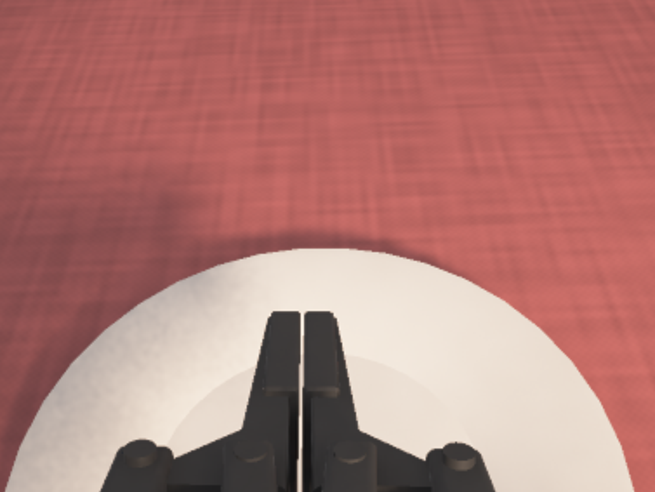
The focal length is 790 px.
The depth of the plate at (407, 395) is 240 mm.
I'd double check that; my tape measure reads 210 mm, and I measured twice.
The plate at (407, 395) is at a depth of 210 mm.
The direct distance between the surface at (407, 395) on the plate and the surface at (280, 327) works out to 86 mm.
